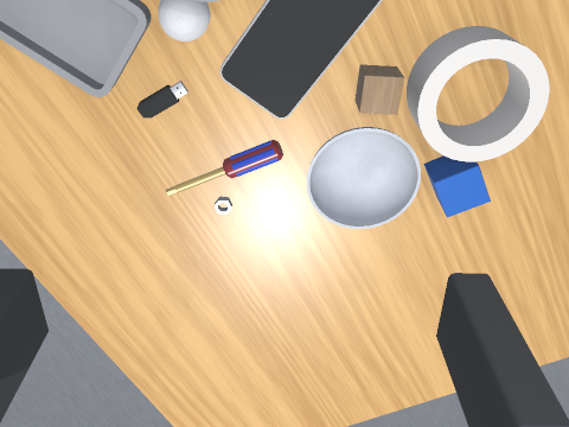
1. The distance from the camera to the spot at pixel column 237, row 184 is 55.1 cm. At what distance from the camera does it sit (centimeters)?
55.1 cm
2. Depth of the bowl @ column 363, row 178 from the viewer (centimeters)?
54.5 cm
